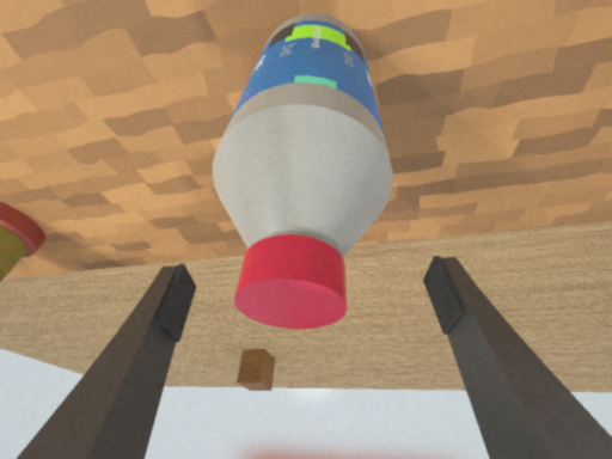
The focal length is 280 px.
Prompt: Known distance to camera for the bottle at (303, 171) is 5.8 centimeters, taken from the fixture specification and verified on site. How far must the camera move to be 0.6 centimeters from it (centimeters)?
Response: 5.2

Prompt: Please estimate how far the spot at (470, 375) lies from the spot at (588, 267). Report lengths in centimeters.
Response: 153.8

